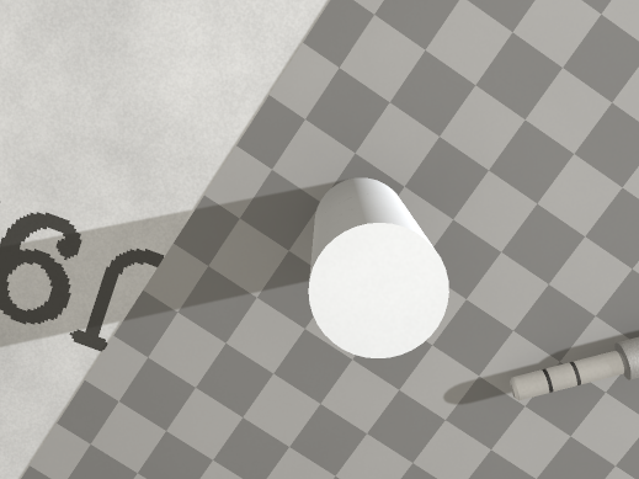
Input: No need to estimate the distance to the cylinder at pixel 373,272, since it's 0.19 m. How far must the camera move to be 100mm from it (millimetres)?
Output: 90mm
